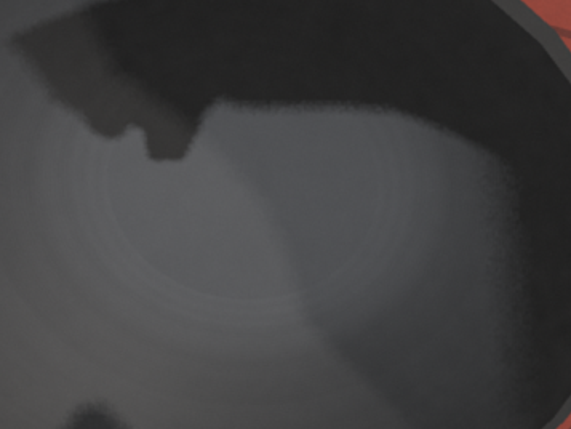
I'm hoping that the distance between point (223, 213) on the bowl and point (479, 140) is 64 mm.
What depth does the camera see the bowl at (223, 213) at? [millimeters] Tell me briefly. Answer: 199 mm.
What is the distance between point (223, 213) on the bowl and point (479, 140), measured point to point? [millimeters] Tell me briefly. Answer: About 70 mm apart.
